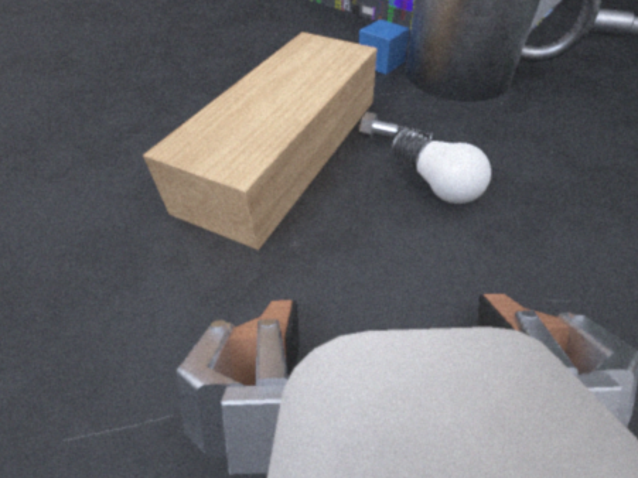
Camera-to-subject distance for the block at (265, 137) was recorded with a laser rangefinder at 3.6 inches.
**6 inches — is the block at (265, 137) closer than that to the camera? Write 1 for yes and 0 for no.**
1

